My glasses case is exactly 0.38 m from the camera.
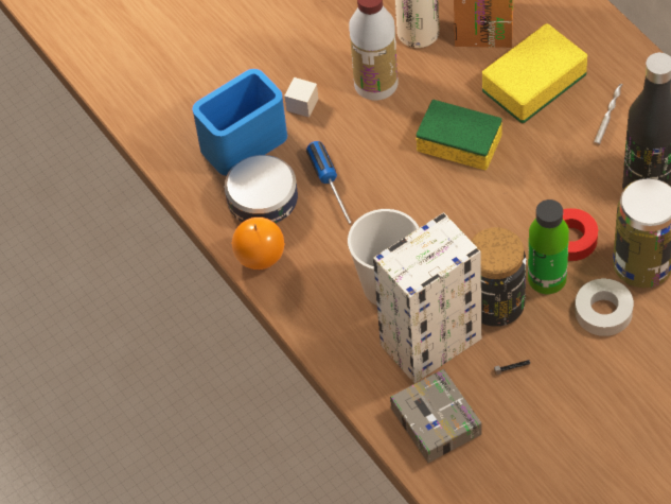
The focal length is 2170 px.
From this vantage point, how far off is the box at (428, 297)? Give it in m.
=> 2.32
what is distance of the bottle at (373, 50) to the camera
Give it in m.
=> 2.59
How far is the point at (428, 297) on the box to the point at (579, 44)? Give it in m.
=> 0.53
